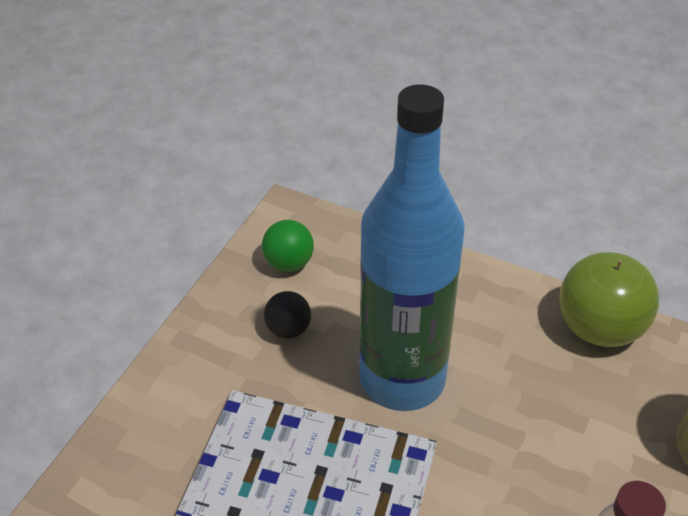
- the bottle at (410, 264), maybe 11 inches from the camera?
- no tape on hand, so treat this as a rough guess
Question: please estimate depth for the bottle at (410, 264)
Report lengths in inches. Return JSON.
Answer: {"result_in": 26.7}

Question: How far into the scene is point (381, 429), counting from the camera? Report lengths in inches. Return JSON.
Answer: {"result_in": 30.9}

